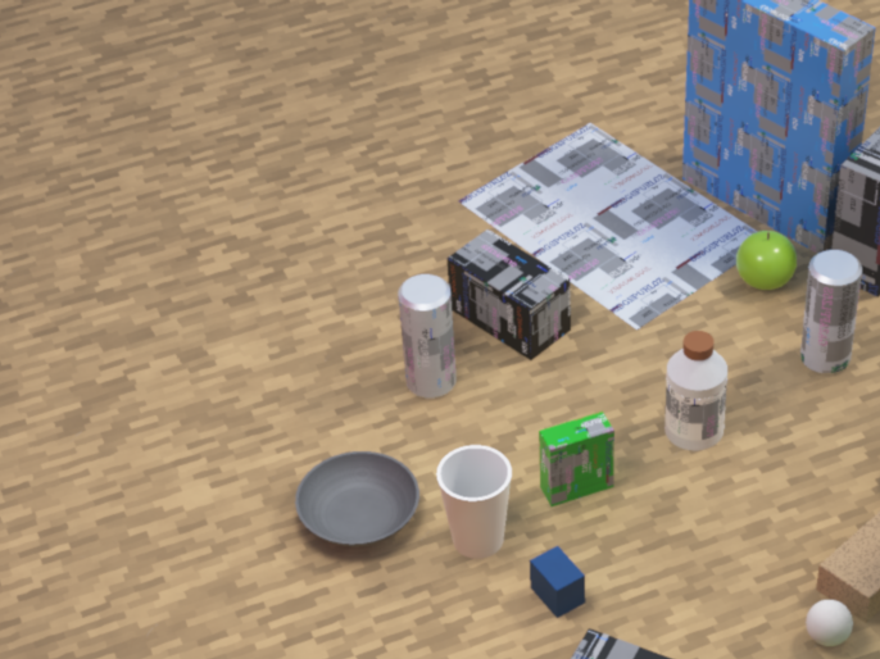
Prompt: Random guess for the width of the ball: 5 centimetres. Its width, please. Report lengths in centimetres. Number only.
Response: 4

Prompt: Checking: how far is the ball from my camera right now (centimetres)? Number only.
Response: 188

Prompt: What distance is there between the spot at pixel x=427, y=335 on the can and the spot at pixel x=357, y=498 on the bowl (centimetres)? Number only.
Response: 18

